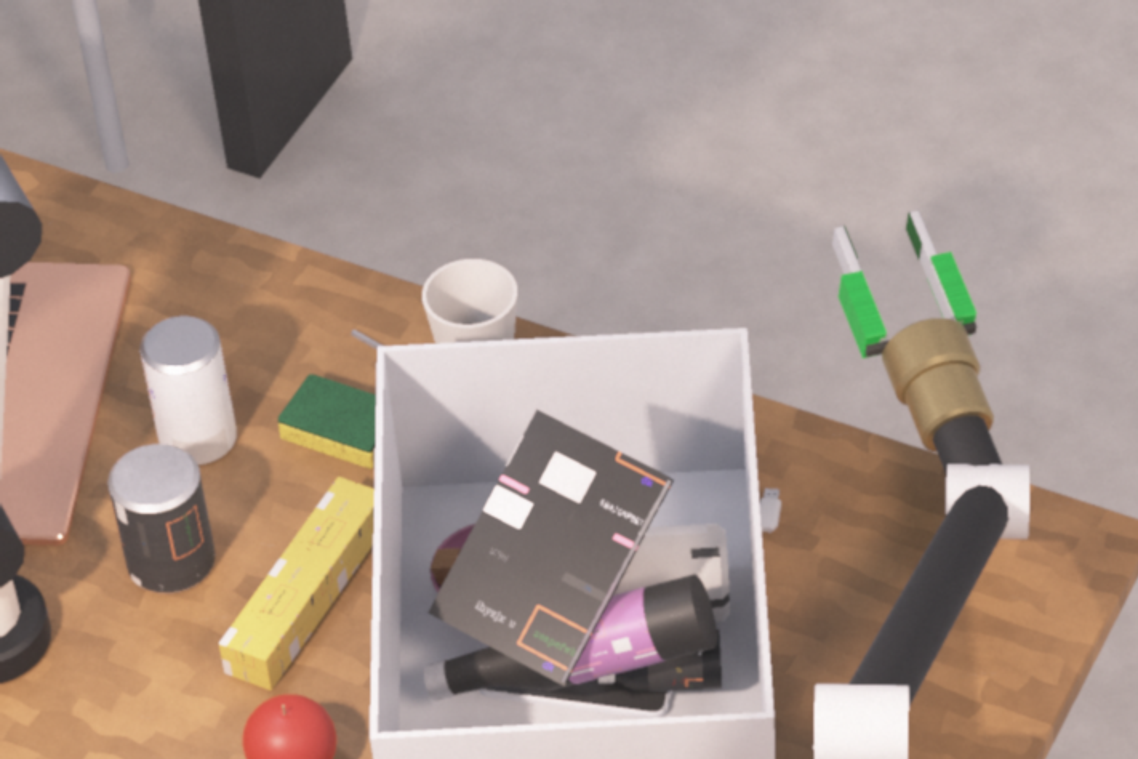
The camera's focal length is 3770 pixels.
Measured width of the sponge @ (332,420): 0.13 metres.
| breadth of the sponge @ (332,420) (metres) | 0.13 |
